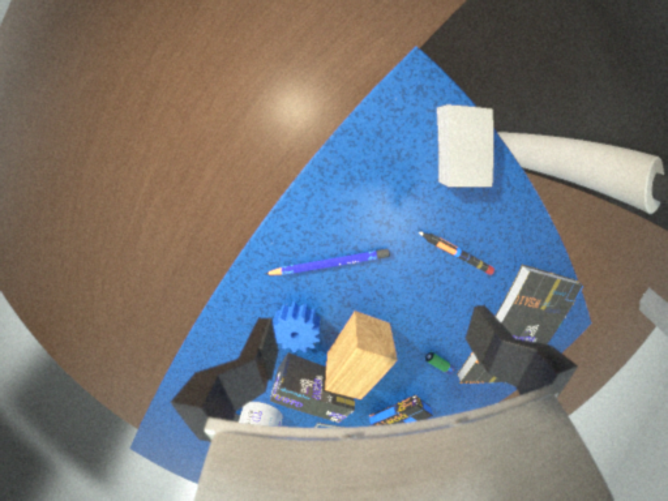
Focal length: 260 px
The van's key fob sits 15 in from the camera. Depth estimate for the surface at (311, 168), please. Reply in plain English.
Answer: 8.4 in.
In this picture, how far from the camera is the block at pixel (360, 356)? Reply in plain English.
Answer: That's 8.7 in.
